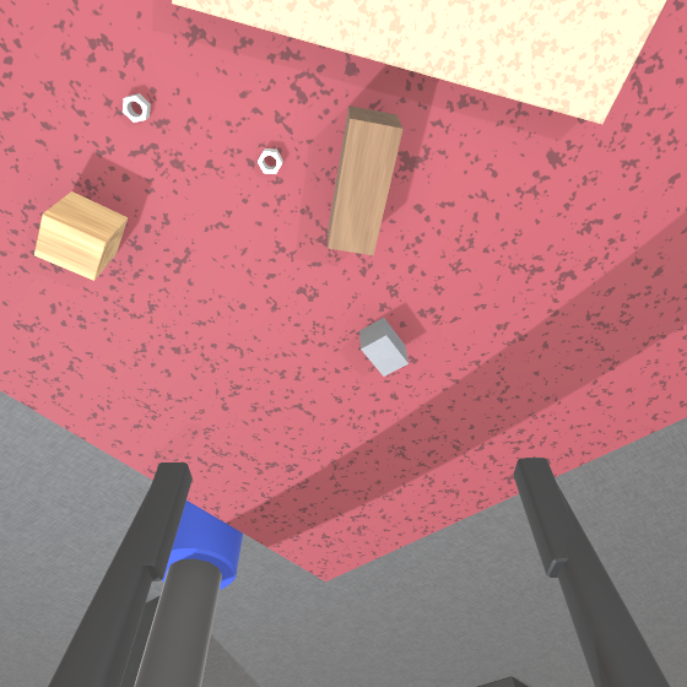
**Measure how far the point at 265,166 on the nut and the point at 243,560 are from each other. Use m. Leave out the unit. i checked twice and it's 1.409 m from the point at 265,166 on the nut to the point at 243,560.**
1.409

